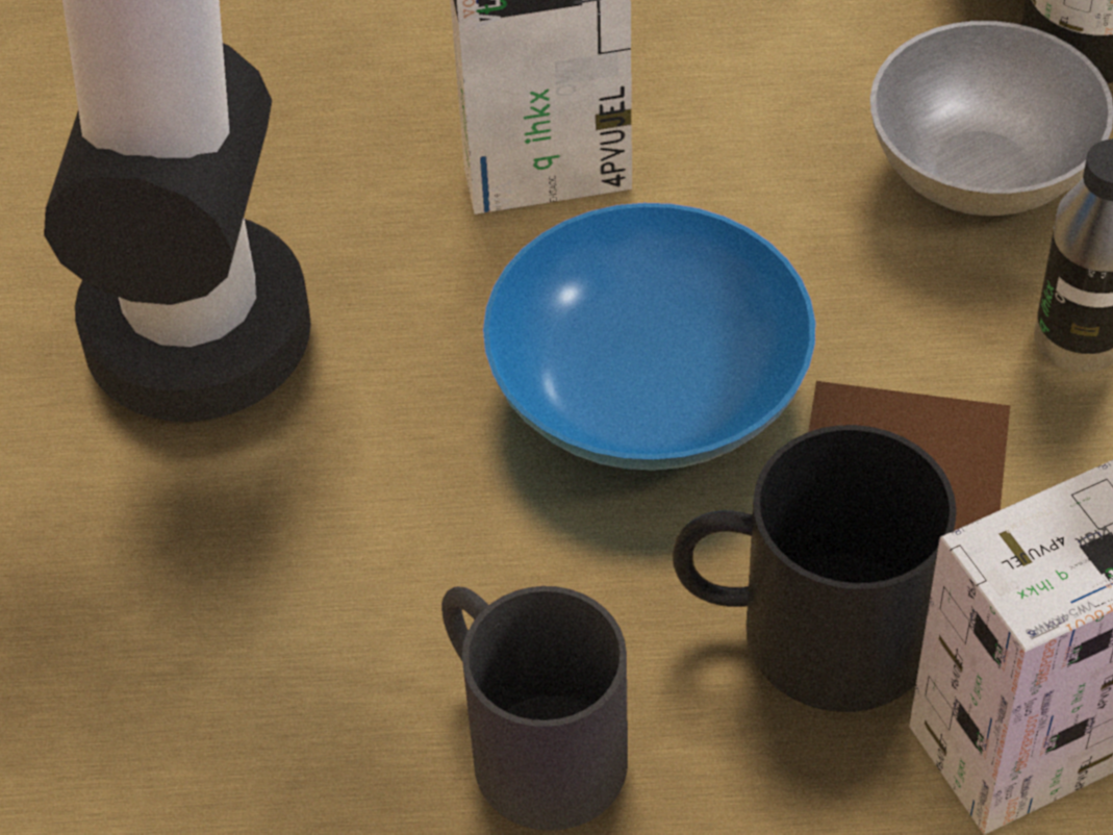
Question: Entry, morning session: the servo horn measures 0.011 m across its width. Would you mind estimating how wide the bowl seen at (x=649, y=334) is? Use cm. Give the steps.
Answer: Distance ≈ 129.2 cm
Endpoints: (484, 336), (814, 336)
Size in pixels = 814 - 484 = 330 px
Focal length ≈ 2490 px
Real size = distance · size in pixels / focal length = 129.2 · 330 / 2490 = 17.1 cm
